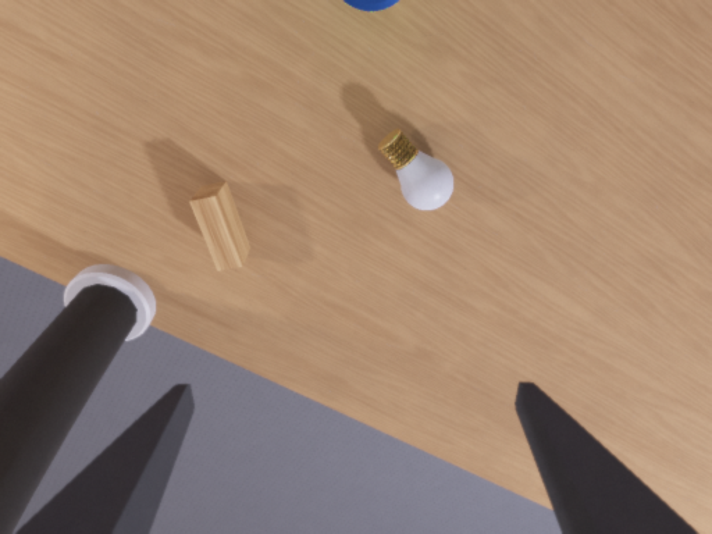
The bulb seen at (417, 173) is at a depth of 418 mm.
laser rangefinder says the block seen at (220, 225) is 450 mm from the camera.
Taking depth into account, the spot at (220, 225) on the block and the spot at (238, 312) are 132 mm apart.
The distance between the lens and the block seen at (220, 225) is 450 mm.
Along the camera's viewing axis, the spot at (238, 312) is 547 mm out.
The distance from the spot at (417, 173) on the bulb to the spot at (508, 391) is 331 mm.
